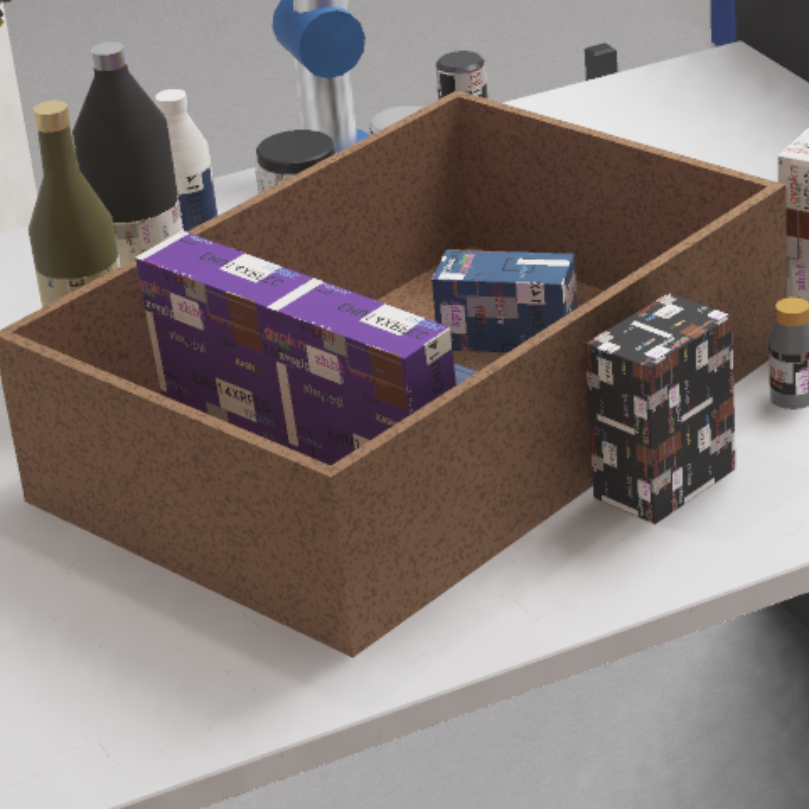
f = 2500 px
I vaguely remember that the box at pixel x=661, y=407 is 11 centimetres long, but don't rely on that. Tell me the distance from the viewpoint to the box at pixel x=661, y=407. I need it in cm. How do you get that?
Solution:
True size ≈ 18.5 cm
Opposite edges: (658, 301), (663, 518)
Apparent size = √((663 − 658)² + (518 − 301)²) = 217 px
Distance from the camera = focal length × true size ÷ apparent size = 2500 × 18.5 ÷ 217 = 213.1 cm
